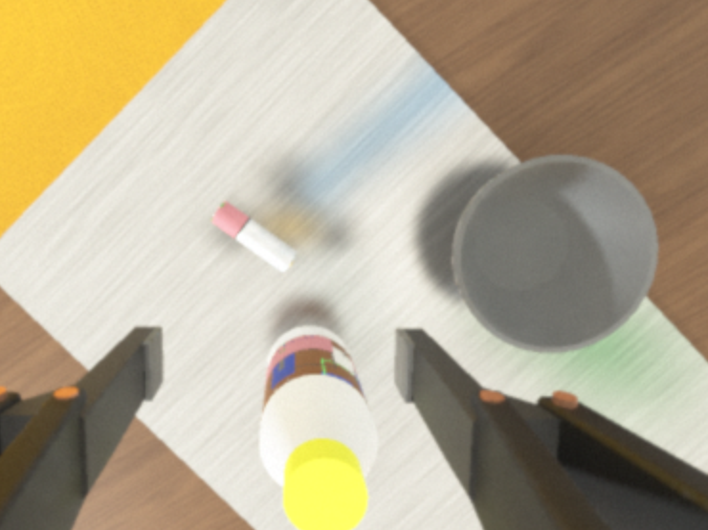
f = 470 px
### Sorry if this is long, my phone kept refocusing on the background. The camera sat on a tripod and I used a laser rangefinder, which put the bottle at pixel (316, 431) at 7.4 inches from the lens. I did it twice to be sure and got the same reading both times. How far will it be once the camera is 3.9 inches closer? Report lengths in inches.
3.5 inches.

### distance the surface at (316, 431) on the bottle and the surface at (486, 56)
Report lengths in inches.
8.5 inches.

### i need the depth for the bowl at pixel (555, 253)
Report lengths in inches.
11.4 inches.

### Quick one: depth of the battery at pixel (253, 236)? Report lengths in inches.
9.9 inches.

